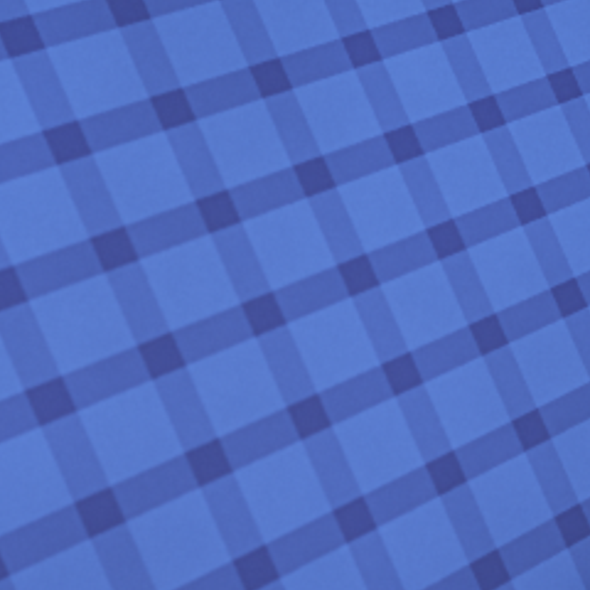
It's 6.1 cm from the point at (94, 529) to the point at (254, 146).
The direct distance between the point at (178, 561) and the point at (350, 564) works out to 2.5 cm.
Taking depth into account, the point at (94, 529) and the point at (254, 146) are 6.1 cm apart.
